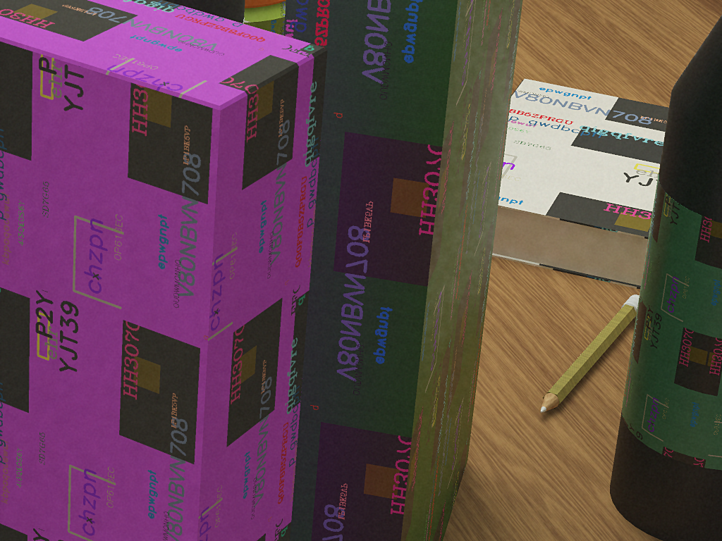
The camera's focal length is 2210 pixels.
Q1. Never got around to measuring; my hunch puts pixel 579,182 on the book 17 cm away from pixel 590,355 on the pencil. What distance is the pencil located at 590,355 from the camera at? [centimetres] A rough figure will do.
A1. 104 cm

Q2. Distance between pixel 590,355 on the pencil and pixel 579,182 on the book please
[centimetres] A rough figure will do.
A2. 15 cm

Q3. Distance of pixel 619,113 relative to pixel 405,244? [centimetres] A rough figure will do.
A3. 57 cm

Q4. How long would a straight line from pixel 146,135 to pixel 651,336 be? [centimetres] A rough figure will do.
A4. 38 cm

